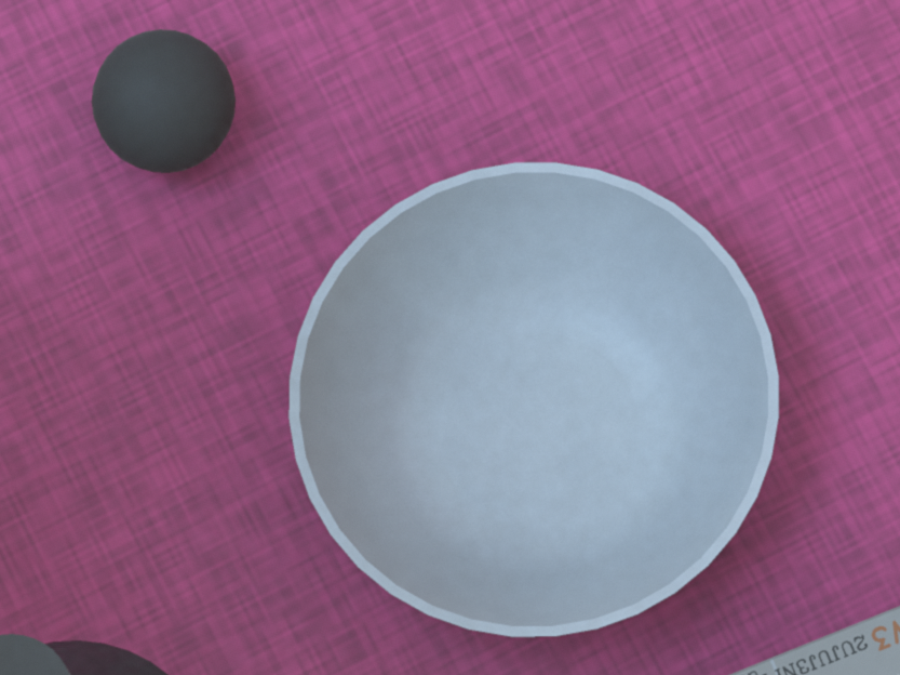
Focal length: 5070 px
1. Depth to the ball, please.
1.49 m.
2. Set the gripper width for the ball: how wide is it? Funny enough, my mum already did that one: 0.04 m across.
0.04 m.
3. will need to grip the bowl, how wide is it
0.13 m.
